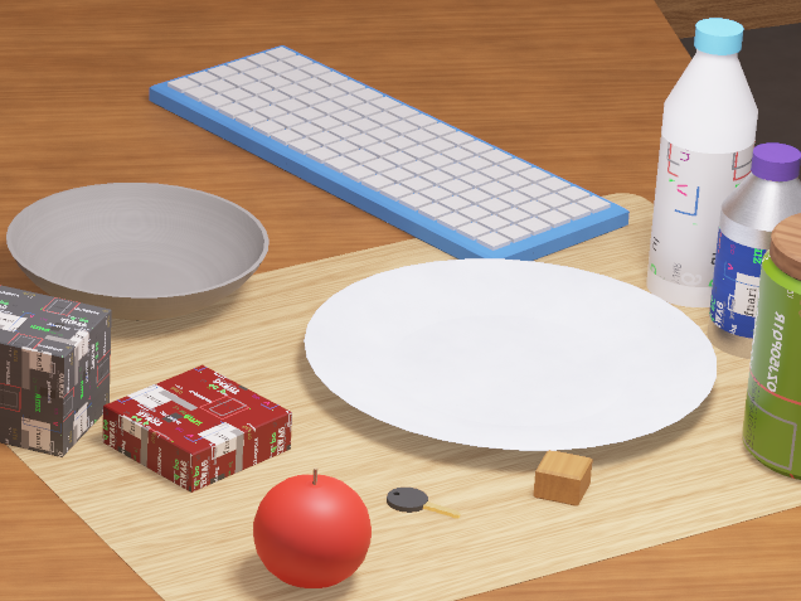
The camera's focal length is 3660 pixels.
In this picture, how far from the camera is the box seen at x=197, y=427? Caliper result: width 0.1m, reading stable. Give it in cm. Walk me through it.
Physical size = 10.0 cm (from the question)
Edge pixels: (128, 457), (267, 399)
Size in the image = √((267 − 128)² + (457 − 399)²) = 151 px
Depth = focal length × physical size ÷ size in the image = 3660 × 10.0 ÷ 151 = 242.4 cm
